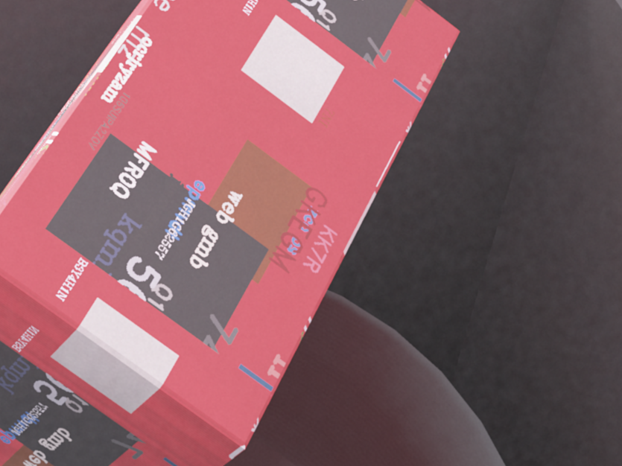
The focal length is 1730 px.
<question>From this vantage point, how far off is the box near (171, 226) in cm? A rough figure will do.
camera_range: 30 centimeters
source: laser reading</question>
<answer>The camera is 30 centimeters from the box near (171, 226).</answer>
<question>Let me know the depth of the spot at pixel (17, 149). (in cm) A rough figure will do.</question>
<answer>It's 44 centimeters away.</answer>
